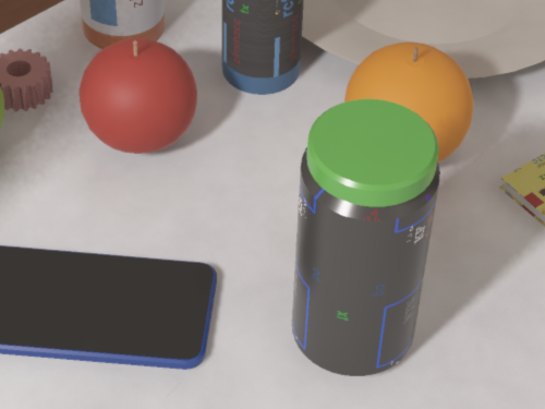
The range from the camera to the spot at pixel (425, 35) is 0.943 meters.
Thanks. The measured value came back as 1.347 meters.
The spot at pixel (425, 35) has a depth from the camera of 1.347 meters.
